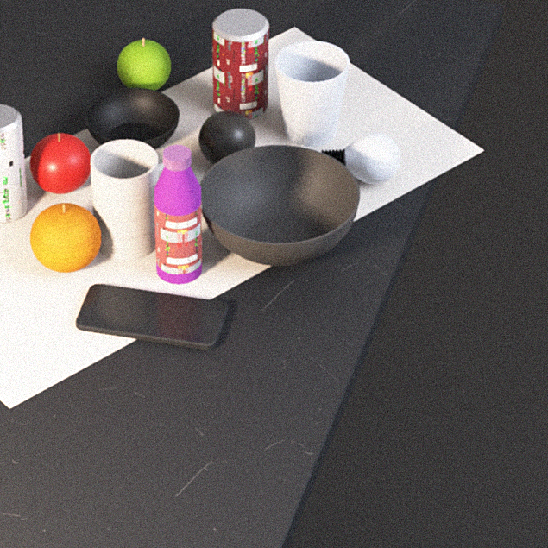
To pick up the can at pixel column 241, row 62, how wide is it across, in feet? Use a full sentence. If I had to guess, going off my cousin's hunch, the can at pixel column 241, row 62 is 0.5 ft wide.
Width-wise, the can at pixel column 241, row 62 comes in at 0.2 ft.
